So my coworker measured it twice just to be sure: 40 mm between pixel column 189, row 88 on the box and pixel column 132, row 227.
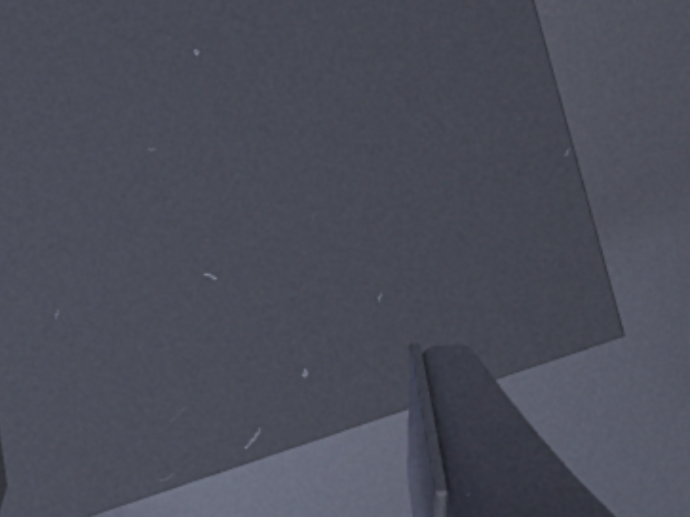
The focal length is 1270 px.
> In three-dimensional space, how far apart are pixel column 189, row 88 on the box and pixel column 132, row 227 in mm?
40 mm
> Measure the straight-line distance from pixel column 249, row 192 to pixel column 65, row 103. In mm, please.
about 54 mm
